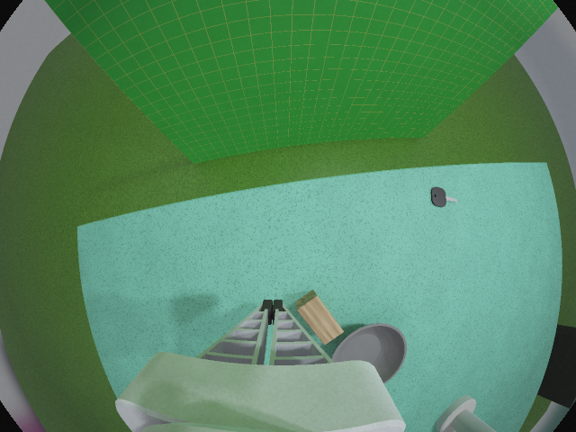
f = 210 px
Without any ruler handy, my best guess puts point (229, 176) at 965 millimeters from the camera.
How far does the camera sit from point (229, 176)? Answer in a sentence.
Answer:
The range from the camera to point (229, 176) is 879 millimeters.
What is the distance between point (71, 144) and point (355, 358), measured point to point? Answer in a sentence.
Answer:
The Euclidean distance from point (71, 144) to point (355, 358) measures 1955 millimeters.
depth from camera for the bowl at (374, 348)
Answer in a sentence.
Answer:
The bowl at (374, 348) sits 210 millimeters from the camera.
